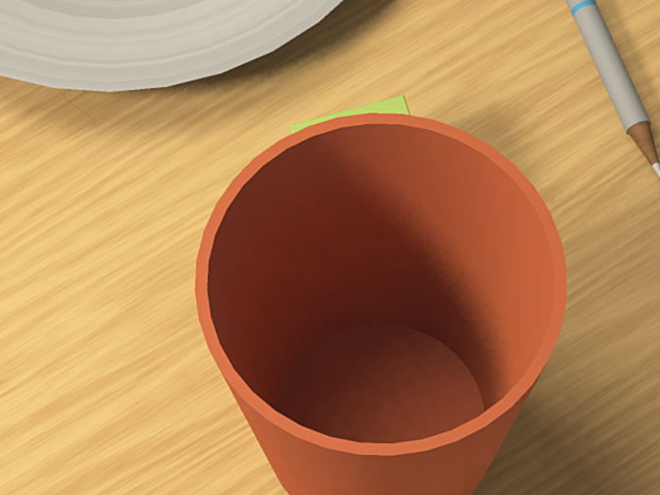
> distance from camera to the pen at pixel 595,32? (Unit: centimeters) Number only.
88.8
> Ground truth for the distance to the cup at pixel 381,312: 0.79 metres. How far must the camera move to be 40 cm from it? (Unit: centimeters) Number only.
39
